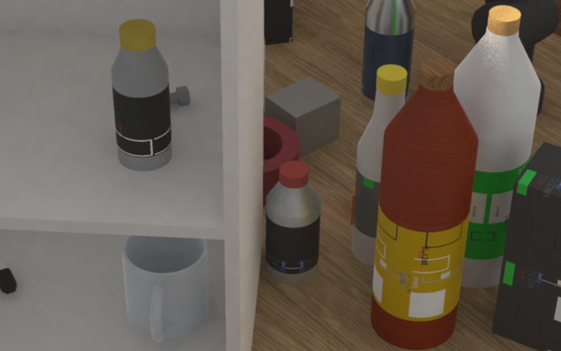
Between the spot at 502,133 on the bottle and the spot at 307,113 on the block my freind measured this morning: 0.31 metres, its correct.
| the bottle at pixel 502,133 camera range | 1.25 metres |
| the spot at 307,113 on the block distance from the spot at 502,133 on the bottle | 0.31 metres |
